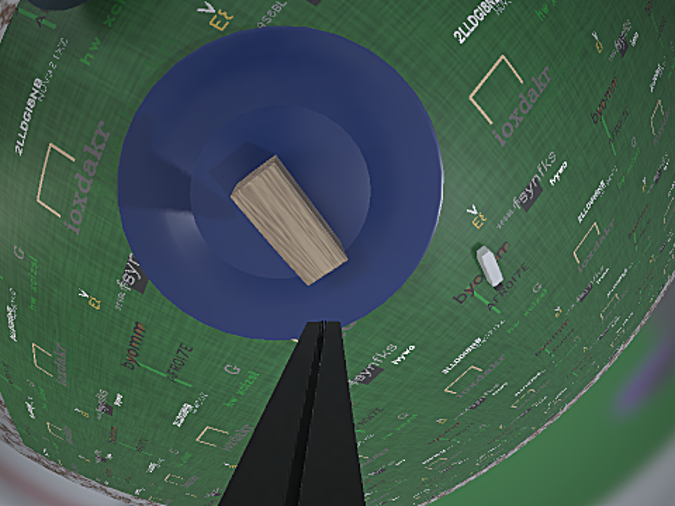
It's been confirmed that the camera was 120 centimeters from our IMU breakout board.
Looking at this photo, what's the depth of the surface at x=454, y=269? Depth: 23.5 centimeters.
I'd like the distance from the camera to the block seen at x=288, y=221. Somewhere near 15.5 centimeters.
